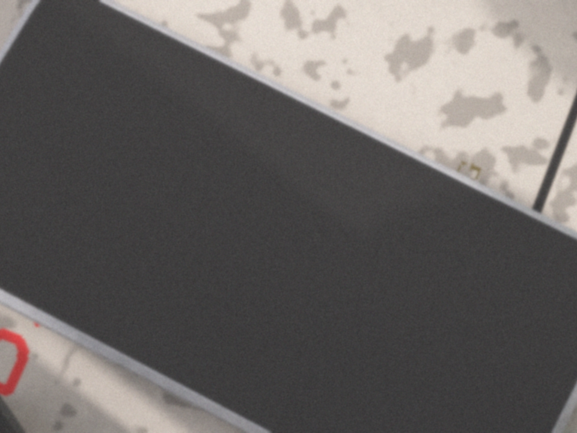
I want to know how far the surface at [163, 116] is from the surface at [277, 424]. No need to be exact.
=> Roughly 0.08 m.
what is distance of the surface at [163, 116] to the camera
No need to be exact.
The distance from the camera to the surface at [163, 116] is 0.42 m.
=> No need to estimate: it's 0.42 m.
